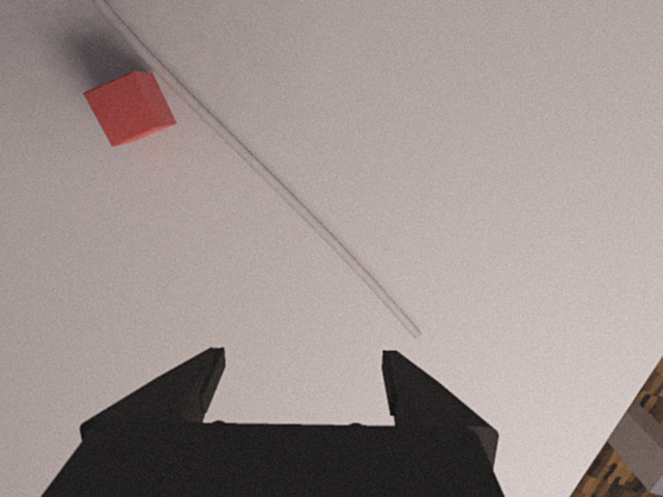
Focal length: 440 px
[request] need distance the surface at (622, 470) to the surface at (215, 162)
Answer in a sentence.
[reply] Taking depth into account, the surface at (622, 470) and the surface at (215, 162) are 188.5 centimetres apart.
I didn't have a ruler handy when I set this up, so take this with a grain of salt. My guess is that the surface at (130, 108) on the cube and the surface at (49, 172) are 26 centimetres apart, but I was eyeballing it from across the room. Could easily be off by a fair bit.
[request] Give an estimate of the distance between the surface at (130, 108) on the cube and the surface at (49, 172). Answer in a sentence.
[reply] From the surface at (130, 108) on the cube to the surface at (49, 172) it is 8.8 centimetres.
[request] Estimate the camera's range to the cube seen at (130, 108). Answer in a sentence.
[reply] Along the camera's viewing axis, the cube seen at (130, 108) is 24.7 centimetres out.
